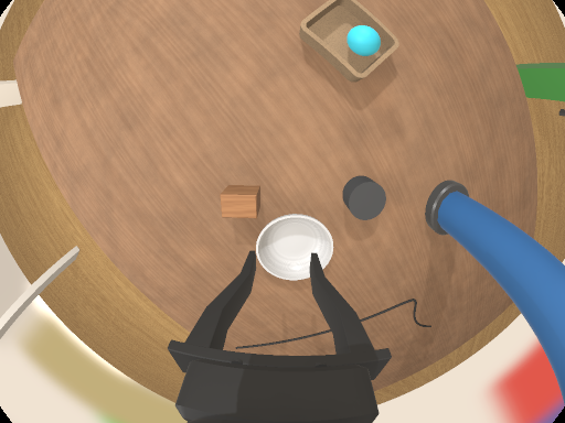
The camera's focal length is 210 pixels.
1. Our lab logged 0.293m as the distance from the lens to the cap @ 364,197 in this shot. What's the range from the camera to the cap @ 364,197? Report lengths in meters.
0.293m.
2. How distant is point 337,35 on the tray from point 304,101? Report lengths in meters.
0.121m.
